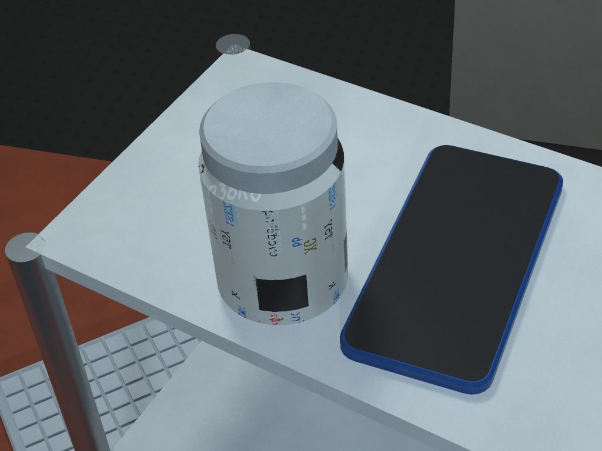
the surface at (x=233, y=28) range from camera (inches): 107
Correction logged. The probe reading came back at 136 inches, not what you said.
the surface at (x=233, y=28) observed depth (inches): 136
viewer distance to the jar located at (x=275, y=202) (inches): 23
